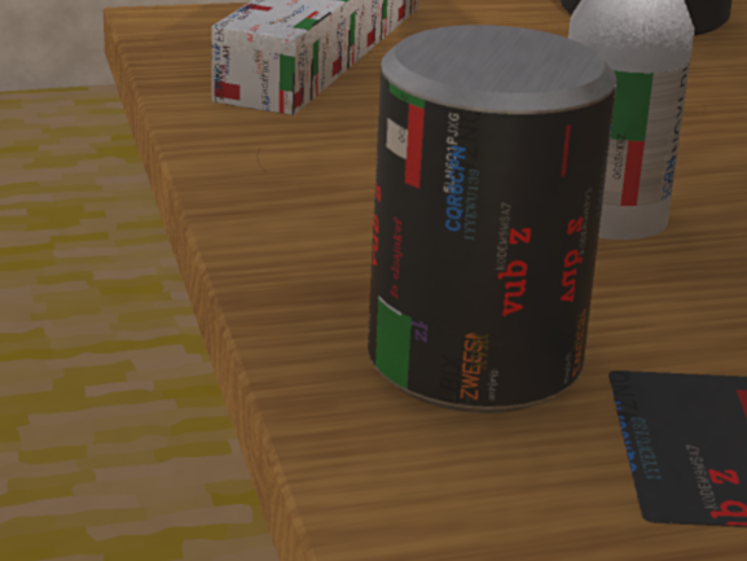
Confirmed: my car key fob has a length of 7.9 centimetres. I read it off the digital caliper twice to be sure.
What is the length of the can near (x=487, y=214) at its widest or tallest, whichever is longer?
12.6 centimetres
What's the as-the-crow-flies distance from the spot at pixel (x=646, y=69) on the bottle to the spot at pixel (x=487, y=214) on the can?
15.8 centimetres
